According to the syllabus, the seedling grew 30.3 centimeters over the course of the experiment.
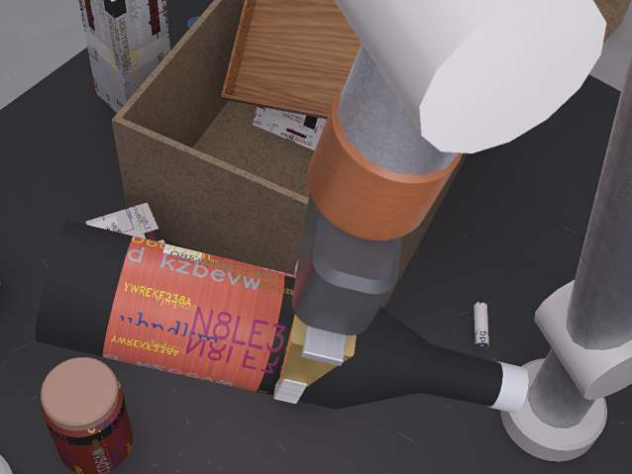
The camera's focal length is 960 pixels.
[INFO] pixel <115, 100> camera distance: 115.3 centimeters
